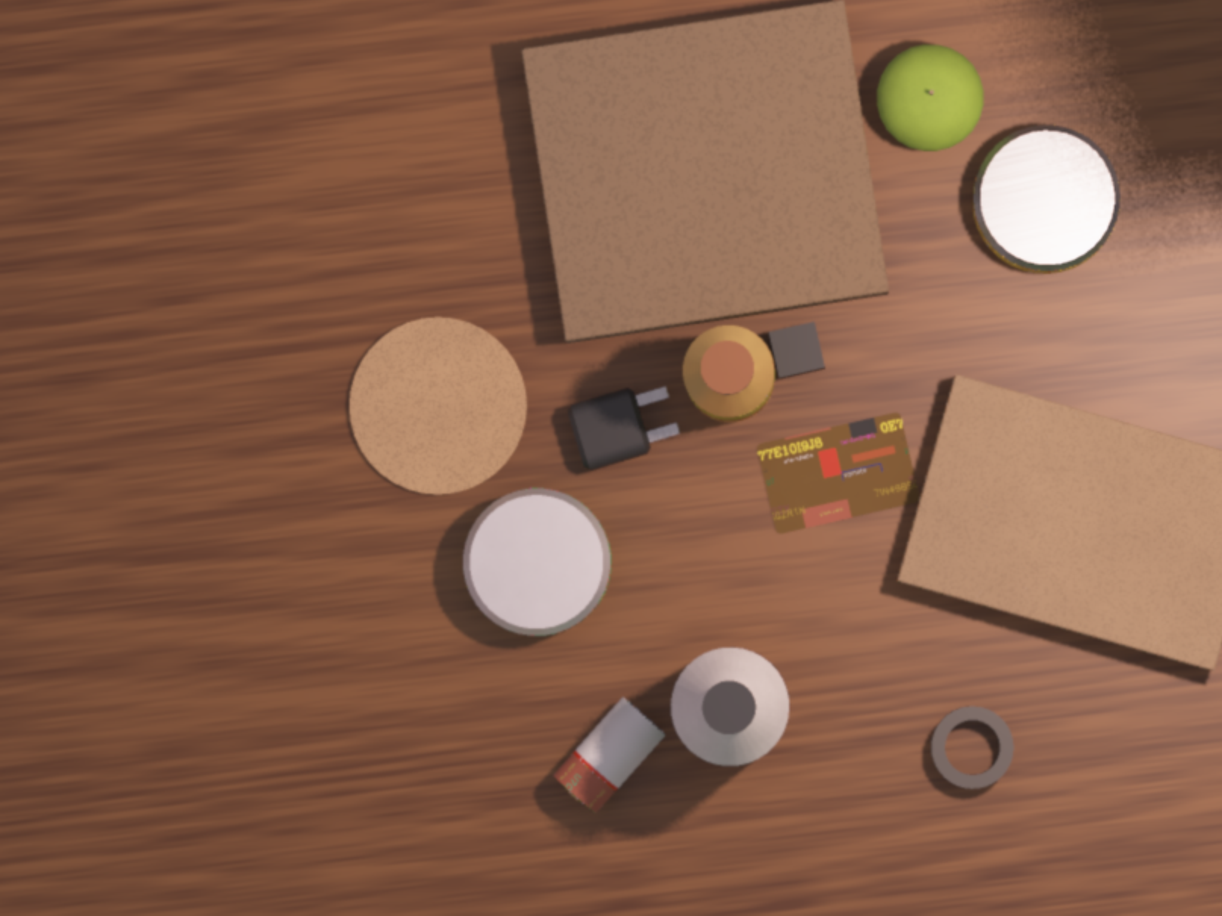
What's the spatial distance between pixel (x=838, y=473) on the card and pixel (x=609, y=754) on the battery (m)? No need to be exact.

0.2m

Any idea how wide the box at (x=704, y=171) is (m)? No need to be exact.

0.2m

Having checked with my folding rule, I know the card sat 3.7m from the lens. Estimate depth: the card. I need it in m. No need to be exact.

3.7m

